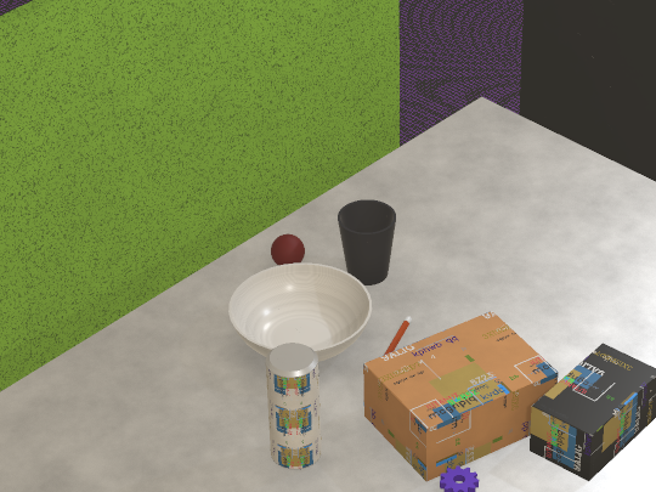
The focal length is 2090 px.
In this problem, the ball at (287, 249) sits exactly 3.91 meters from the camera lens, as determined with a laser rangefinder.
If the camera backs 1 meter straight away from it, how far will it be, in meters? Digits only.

4.91

